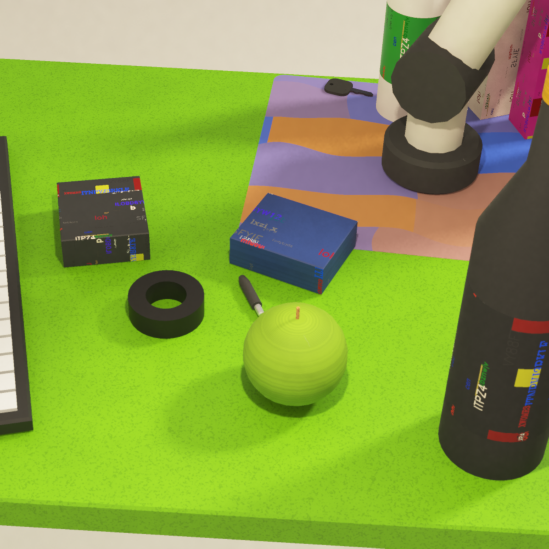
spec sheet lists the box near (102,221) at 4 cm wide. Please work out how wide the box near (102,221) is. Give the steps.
Actual size = 4.0 cm (as stated)
Answer: 4.0 cm
